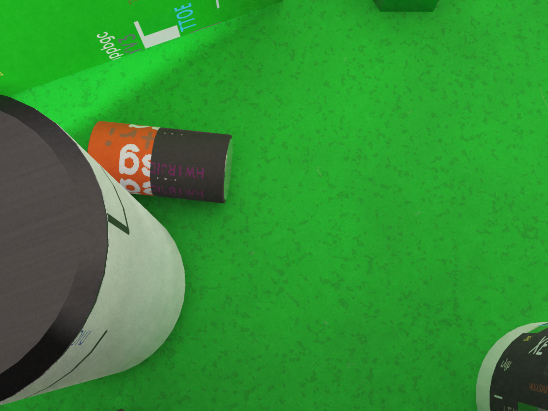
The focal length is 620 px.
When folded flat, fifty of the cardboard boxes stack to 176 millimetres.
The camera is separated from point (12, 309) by 117 millimetres.
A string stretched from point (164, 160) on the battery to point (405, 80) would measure 105 millimetres.
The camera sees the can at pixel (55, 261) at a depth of 118 millimetres.
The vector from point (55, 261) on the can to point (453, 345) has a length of 165 millimetres.
